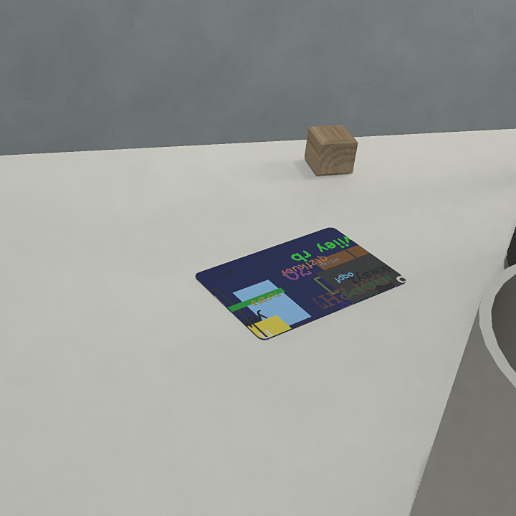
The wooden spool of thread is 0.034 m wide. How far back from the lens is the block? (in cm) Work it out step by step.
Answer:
Actual size ~ 2.9 cm
Edge pixels: (305, 151), (356, 148)
Size in pixels = sqrt((356 - 305)**2 + (151 - 148)**2) = 51 px
Focal length ~ 760 px
Depth = focal length * actual size / size in pixels = 760 * 2.9 / 51 = 43.2 cm
